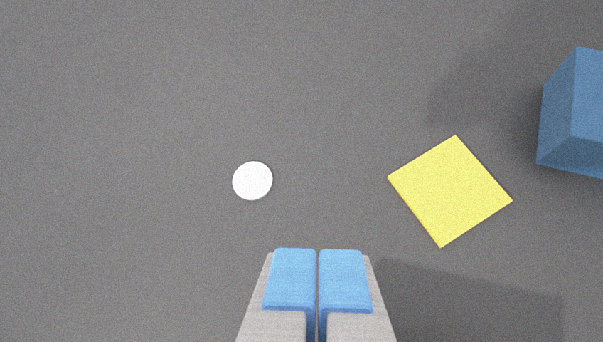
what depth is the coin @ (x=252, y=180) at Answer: roughly 21.8 cm
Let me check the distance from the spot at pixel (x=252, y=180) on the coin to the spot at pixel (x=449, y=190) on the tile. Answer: roughly 10.8 cm
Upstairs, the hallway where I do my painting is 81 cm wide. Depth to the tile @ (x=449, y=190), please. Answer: roughly 20.6 cm
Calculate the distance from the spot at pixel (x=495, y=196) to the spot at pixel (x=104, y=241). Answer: roughly 21.4 cm
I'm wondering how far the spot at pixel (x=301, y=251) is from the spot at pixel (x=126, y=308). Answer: roughly 15.3 cm
